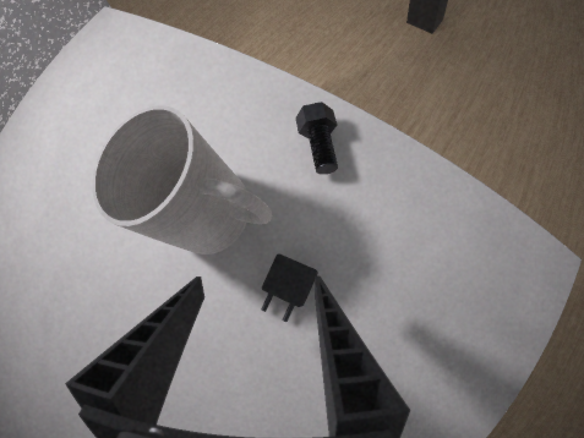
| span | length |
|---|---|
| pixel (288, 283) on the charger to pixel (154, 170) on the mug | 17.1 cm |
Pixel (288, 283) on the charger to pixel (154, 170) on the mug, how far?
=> 17.1 cm
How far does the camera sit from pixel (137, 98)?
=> 38.6 cm
